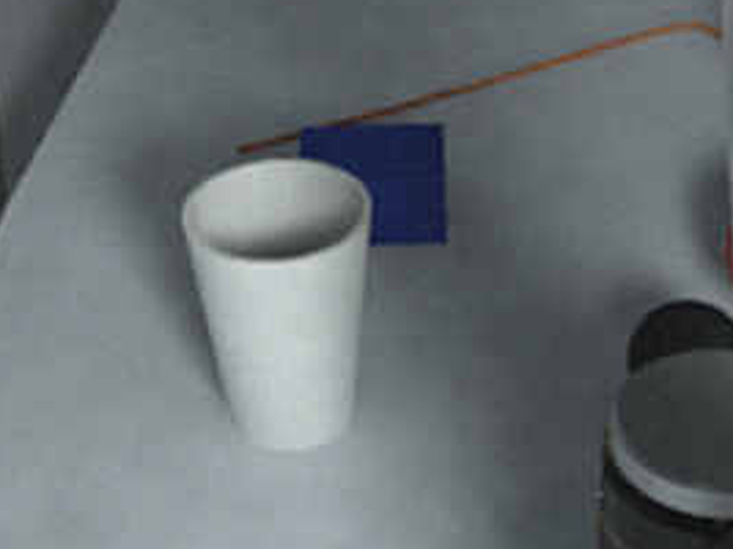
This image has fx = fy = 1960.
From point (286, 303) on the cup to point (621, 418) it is 18.5 centimetres.
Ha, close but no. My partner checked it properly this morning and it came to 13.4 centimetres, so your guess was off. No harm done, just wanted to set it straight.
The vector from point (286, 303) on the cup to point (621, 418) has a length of 13.4 centimetres.
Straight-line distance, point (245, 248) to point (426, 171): 10.4 centimetres.
